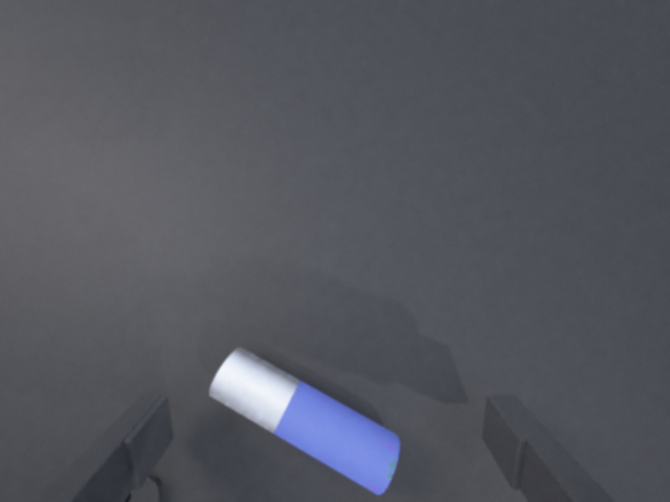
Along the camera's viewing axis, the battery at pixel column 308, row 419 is 4 inches out.
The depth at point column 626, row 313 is 5 inches.
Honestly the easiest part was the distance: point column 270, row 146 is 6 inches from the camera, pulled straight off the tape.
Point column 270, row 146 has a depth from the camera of 6 inches.
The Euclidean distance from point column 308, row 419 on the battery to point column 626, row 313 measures 6 inches.
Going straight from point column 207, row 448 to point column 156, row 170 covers 5 inches.
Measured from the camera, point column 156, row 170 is 6 inches away.
